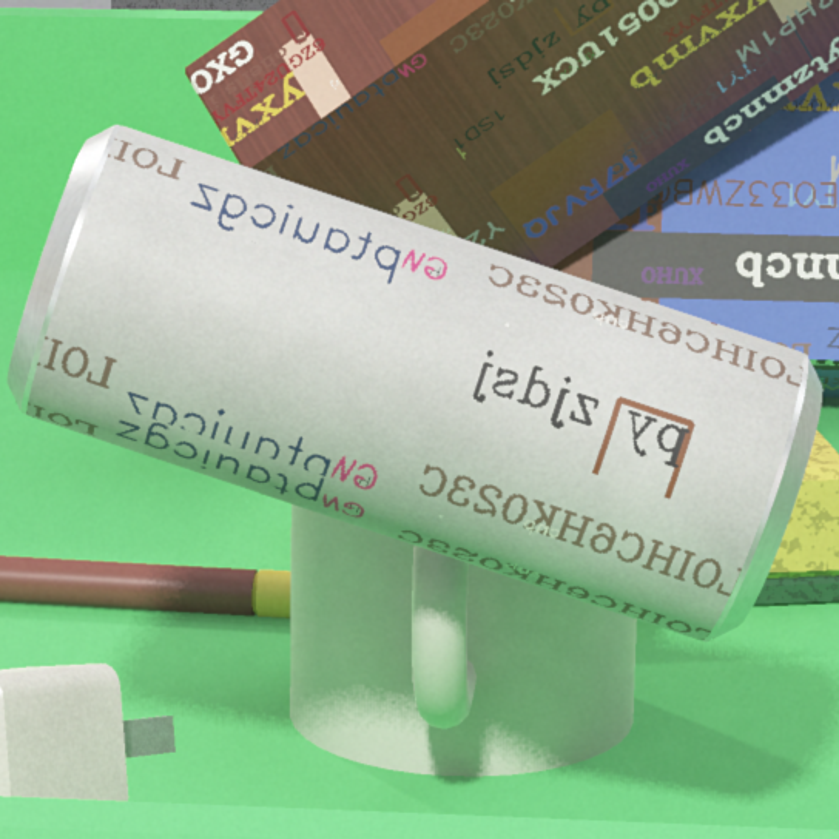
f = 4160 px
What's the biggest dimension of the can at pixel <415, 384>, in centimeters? 13.3 cm.
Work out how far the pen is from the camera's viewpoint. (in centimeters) 88.6 cm.
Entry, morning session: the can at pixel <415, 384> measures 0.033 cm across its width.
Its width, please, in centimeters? Roughly 5.2 cm. The 0.033 cm figure must have the wrong number or unit.
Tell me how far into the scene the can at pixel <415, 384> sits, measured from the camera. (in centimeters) 69.9 cm.
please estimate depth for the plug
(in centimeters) 67.2 cm.
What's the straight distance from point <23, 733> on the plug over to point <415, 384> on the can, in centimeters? 9.1 cm.
